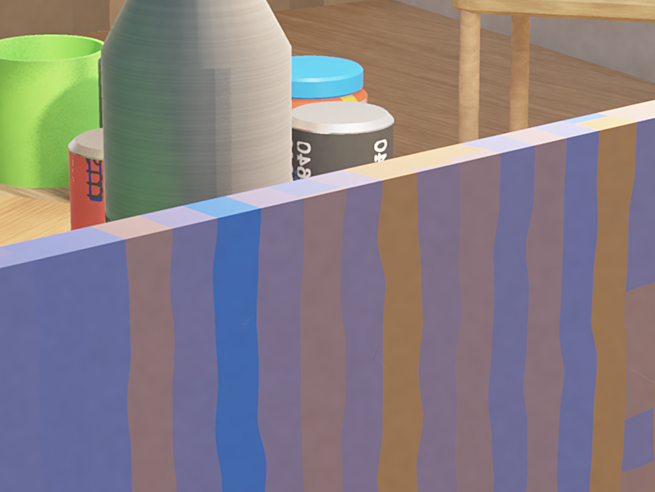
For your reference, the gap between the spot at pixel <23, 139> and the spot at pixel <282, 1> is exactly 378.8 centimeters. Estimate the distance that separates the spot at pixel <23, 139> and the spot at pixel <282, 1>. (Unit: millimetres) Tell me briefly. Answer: It comes to 3788 mm.
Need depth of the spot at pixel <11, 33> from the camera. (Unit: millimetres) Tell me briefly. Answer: 5232 mm.
